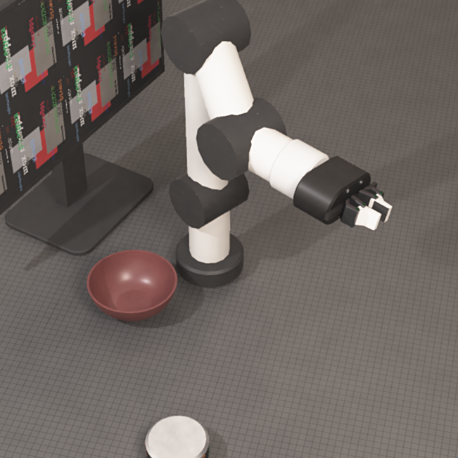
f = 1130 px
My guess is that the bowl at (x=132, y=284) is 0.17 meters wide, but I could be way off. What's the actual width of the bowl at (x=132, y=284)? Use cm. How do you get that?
Depth ≈ 171.9 cm
Edges: (87, 285), (176, 285)
Size in the image = 176 - 87 = 89 px
Real size = depth * size in the image / focal length = 171.9 * 89 / 1130 = 13.5 cm
